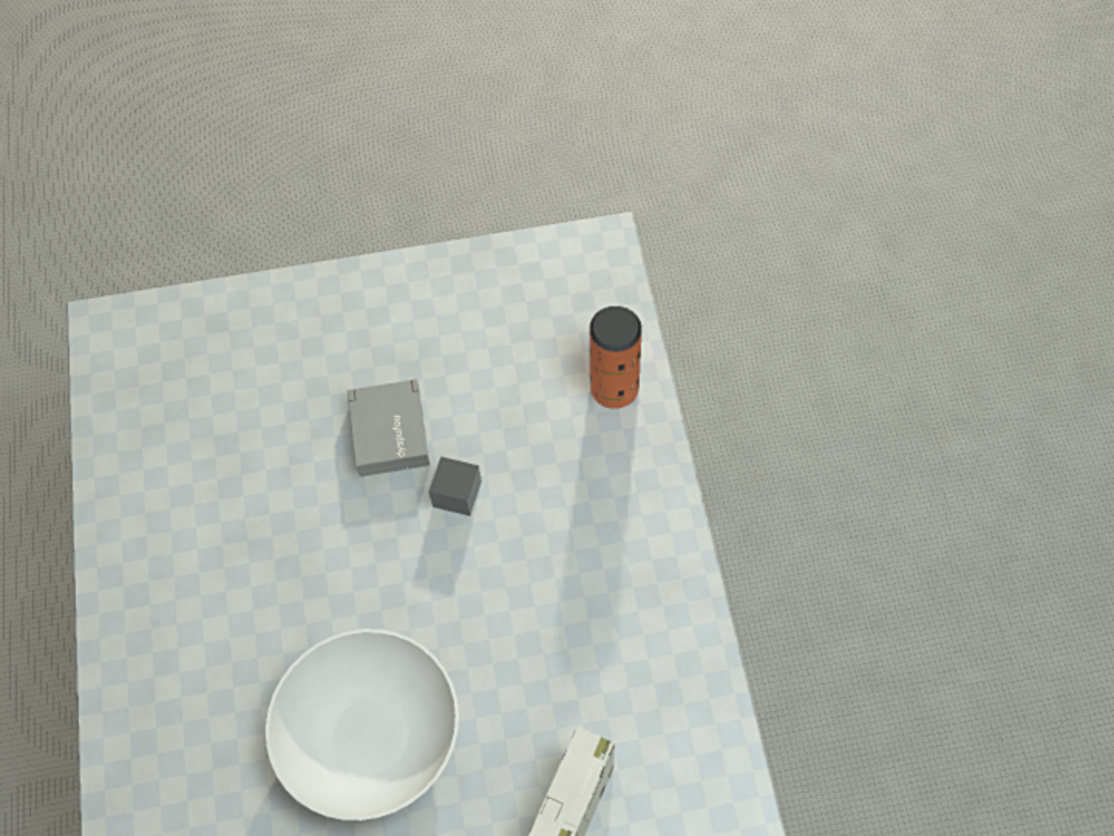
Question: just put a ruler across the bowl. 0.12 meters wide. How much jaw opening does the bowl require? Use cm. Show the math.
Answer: True size = 12.0 cm, as given
Answer: 12.0 cm
